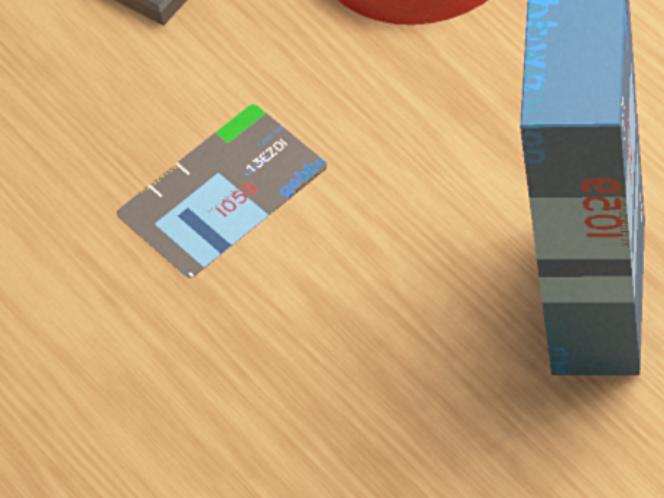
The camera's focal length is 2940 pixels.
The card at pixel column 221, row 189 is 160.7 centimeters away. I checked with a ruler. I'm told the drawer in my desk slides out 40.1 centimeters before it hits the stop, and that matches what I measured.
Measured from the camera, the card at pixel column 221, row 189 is 160.7 centimeters away.
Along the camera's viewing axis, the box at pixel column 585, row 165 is 135.9 centimeters out.
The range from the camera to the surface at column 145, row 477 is 151.1 centimeters.
